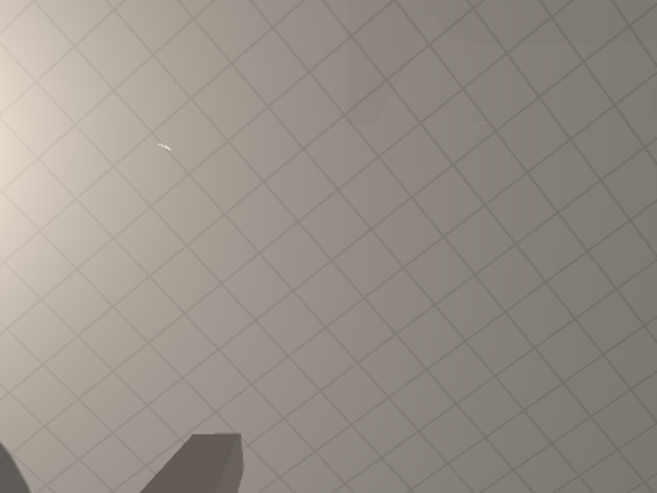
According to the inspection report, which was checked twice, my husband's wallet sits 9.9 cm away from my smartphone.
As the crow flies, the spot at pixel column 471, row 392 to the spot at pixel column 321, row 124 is 8.9 cm.
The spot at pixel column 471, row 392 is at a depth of 20.3 cm.
